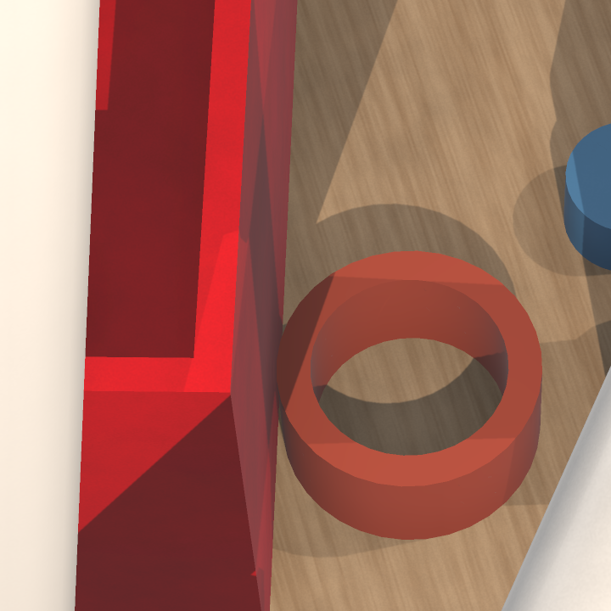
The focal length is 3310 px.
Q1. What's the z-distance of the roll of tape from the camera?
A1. Estimated at 1.31 m.

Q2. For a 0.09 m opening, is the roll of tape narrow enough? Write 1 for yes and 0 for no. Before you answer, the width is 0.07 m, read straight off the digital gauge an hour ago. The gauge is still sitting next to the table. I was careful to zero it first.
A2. 1

